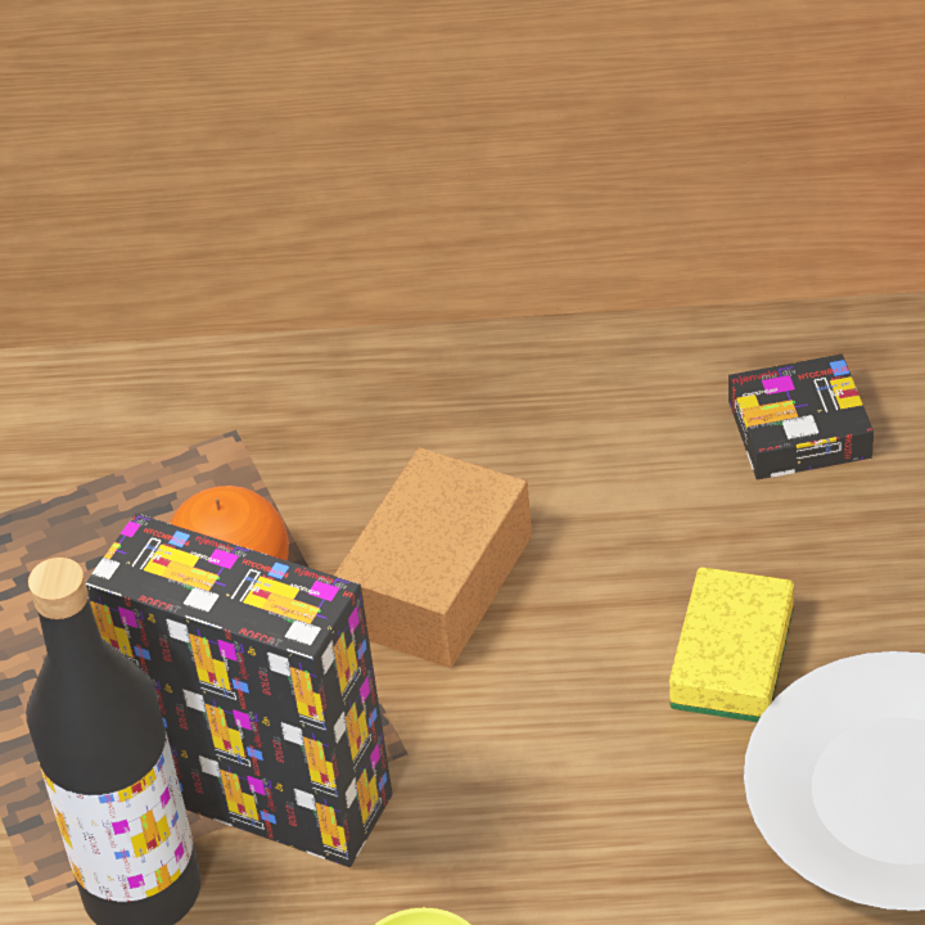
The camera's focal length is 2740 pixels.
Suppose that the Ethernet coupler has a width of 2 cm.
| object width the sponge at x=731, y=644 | 7 cm |
